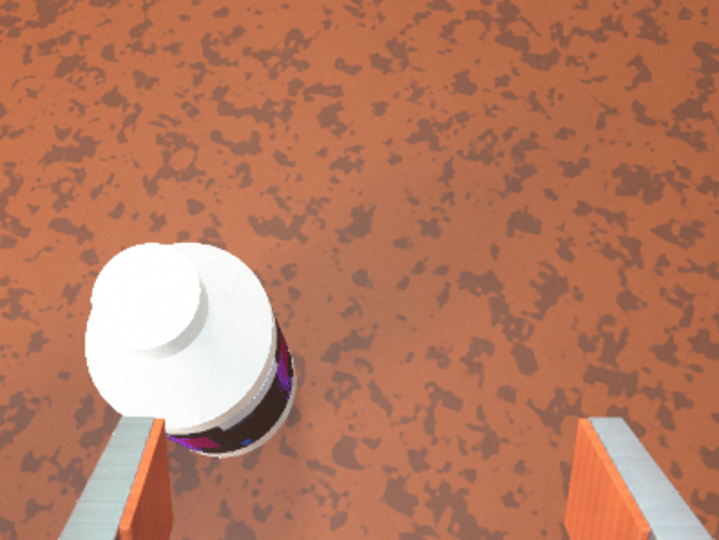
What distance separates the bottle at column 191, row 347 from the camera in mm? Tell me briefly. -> Roughly 211 millimeters.
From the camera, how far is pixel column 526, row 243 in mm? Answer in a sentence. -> It's roughly 339 millimeters from the lens.
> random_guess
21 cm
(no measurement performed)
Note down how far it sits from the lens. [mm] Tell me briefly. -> Estimated at 339 millimeters.
